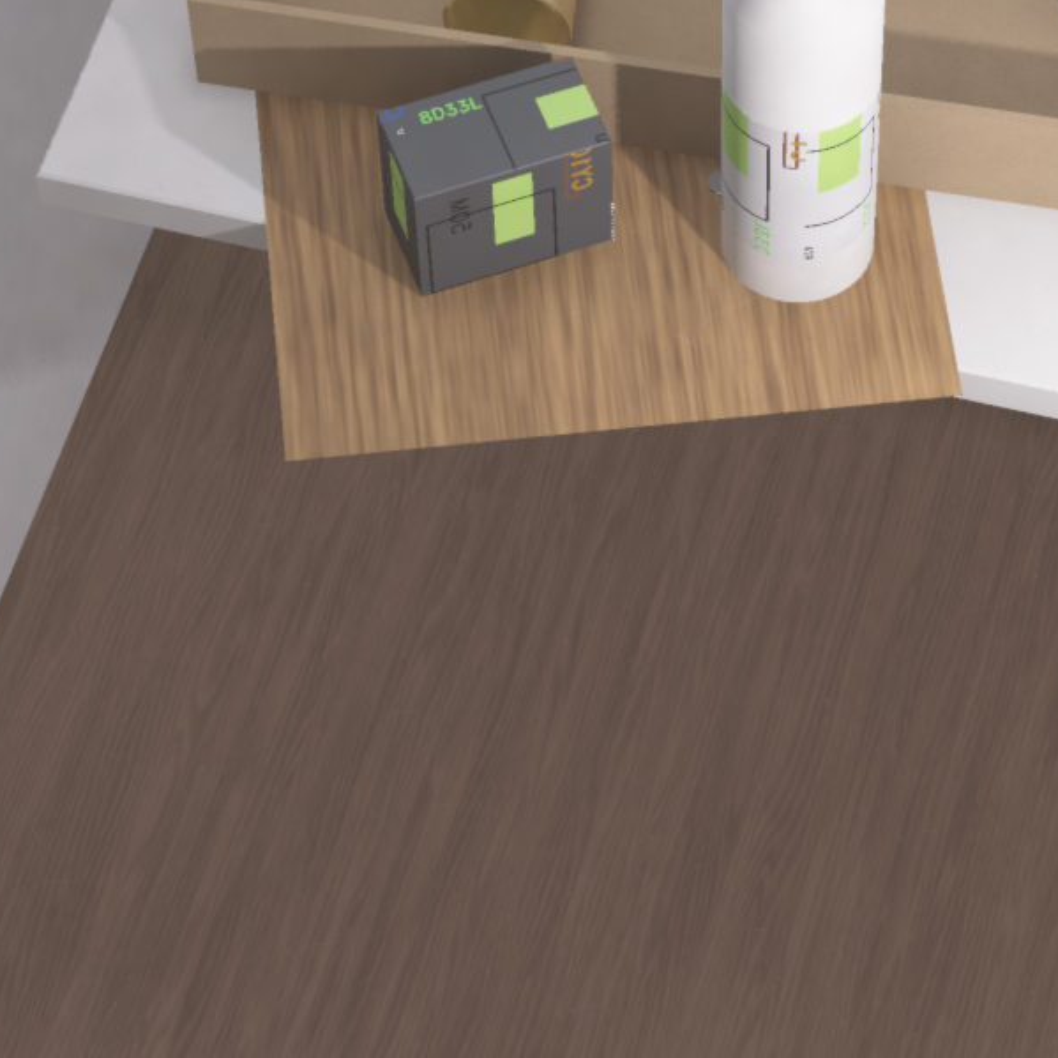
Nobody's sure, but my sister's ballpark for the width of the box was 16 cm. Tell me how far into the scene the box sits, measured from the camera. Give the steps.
Actual span ≈ 13.9 cm
Endpoints: (386, 208), (609, 141)
Apparent span = √((609 - 386)² + (208 - 141)²) = 233 px
Focal length ≈ 4800 px
Depth = focal length × actual span / apparent span = 4800 × 13.9 / 233 = 286.4 cm
